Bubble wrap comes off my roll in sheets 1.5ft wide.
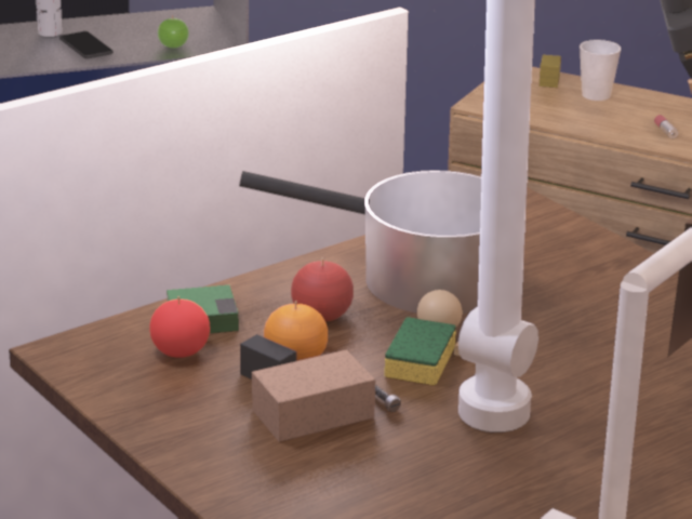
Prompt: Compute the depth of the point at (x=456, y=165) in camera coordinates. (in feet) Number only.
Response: 11.9

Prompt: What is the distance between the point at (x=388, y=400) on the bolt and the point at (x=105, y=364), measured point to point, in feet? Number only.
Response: 1.2

